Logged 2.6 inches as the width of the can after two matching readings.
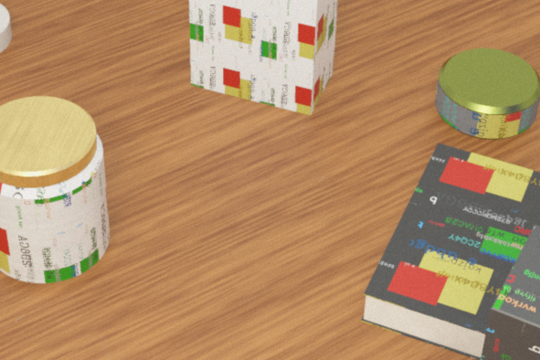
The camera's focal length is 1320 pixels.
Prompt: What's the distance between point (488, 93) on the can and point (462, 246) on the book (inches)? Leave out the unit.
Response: 5.3

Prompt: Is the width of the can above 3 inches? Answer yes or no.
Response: No

